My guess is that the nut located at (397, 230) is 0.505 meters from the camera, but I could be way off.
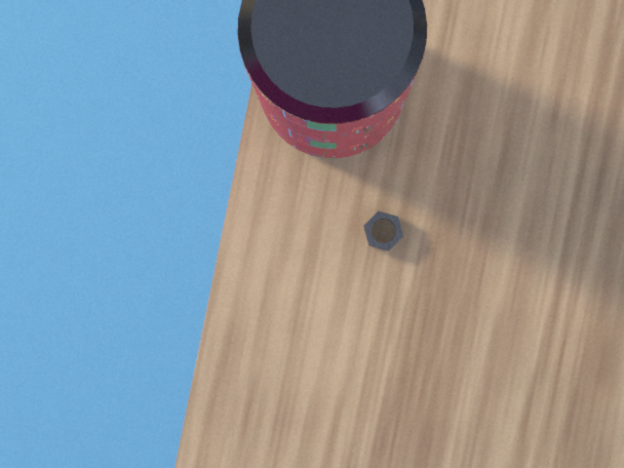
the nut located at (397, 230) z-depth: 0.547 meters
